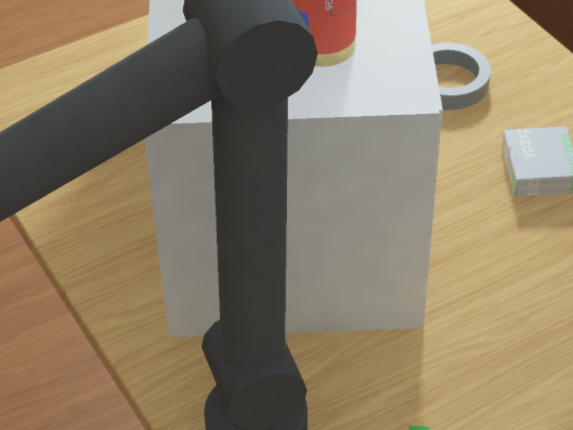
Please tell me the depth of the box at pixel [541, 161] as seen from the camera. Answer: 1628 mm.
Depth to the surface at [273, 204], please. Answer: 1144 mm.
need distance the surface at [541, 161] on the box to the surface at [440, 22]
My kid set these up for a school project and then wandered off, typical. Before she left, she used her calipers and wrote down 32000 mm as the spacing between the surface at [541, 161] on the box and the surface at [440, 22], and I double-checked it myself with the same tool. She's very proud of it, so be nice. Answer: 32000 mm can't be right. It looks like about 320 mm.
